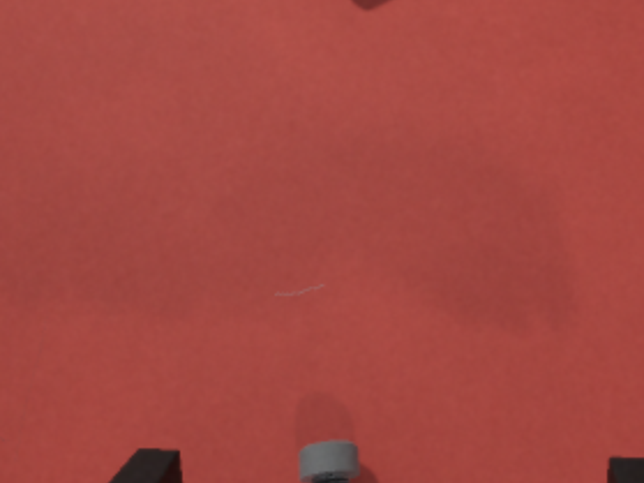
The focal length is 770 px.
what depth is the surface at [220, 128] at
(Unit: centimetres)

21.4 centimetres

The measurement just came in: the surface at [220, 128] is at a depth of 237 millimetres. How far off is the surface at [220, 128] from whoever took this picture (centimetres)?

23.7 centimetres

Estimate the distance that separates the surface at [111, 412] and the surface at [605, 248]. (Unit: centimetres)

13.3 centimetres

